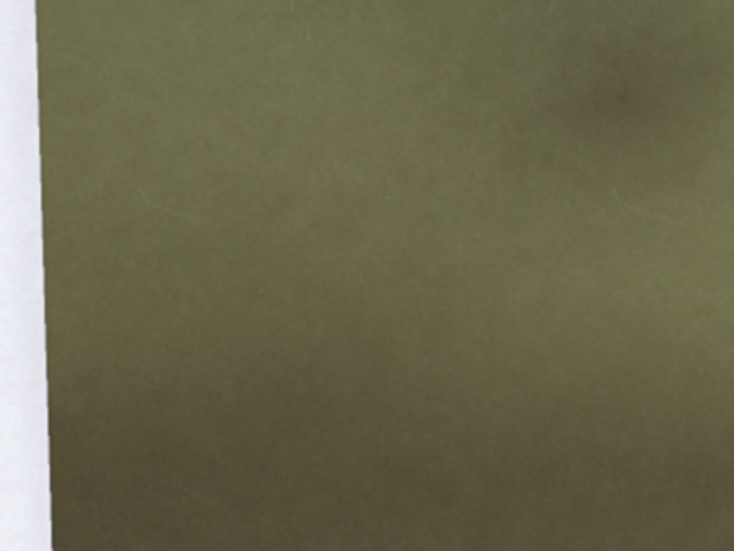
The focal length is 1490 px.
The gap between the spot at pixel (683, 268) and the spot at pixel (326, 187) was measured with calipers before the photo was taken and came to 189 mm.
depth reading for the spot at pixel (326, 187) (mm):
715
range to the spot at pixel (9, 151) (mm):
164
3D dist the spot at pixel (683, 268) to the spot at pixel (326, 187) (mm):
189
